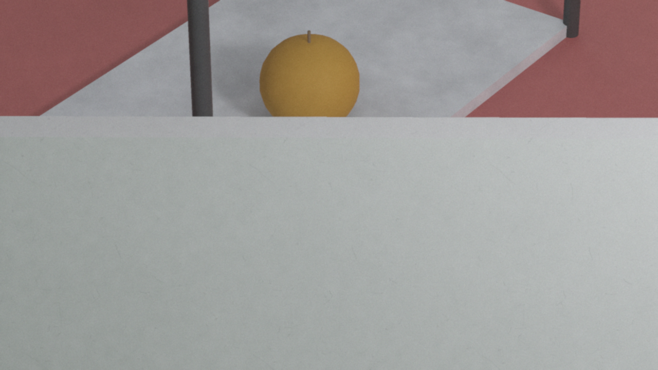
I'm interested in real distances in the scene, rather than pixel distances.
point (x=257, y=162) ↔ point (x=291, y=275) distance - 7 centimetres
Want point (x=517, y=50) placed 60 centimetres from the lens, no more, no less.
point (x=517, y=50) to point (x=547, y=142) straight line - 78 centimetres
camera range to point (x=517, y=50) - 193 centimetres
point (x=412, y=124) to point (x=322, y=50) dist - 62 centimetres
